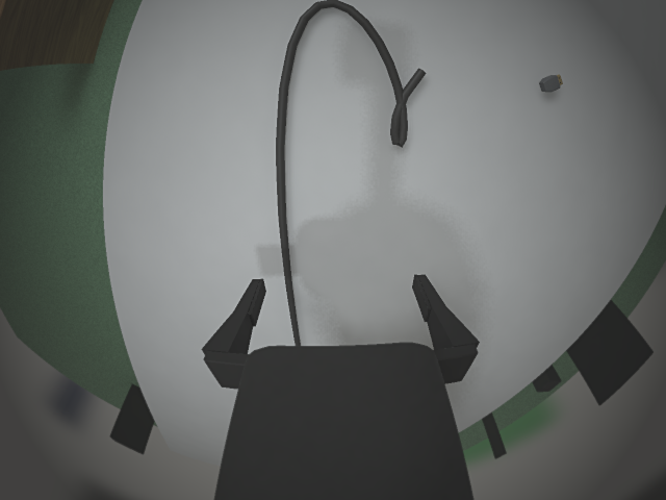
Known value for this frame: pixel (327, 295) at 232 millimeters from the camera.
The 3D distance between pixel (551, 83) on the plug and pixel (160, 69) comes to 296 millimeters.
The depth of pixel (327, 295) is 232 millimeters.
